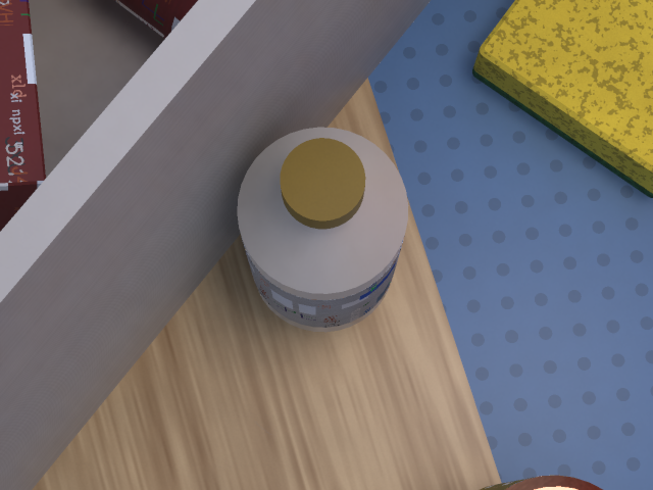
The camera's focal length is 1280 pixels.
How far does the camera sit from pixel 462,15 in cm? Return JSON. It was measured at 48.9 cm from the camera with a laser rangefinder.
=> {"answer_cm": 48.9}
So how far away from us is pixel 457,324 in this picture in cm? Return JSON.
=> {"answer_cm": 46.4}
